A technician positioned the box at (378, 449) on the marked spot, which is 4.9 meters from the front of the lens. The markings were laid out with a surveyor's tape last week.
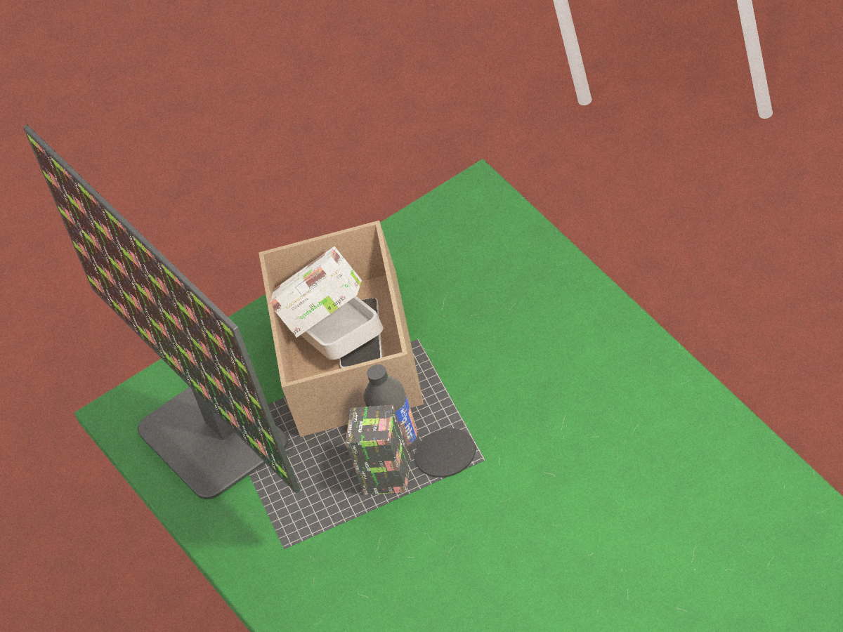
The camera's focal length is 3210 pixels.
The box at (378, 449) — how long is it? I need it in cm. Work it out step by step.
Distance = 490.0 cm (from the question)
Opposite edges: (363, 407), (392, 492)
Apparent size = √((392 - 363)² + (492 - 407)²) = 90 px
Actual size = distance · apparent size / focal length = 490.0 · 90 / 3210 = 13.7 cm
